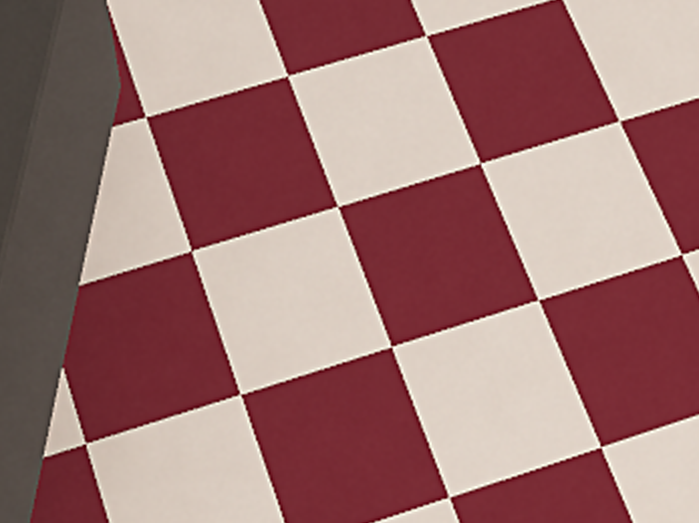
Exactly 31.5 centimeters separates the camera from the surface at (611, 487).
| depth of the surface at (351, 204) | 33.7 centimeters |
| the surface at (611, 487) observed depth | 31.5 centimeters |
